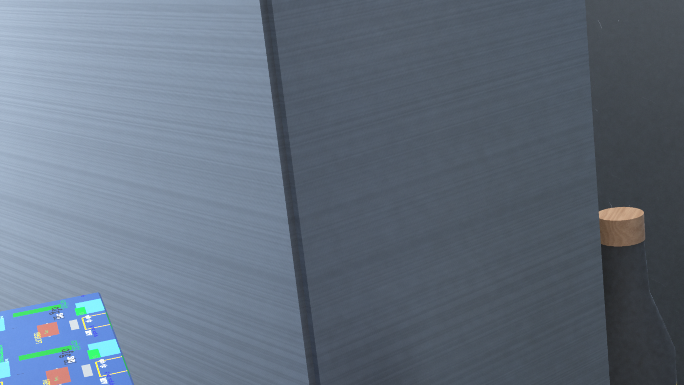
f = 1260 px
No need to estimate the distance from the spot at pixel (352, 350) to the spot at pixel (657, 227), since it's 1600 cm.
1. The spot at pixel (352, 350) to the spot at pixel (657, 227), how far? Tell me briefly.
Roughly 69.7 cm. The 1600 cm figure must have the wrong number or unit.
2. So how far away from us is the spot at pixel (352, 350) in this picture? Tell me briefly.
I'd estimate 54.9 cm.
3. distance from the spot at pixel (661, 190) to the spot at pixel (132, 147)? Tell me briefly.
Approximately 68.5 cm.
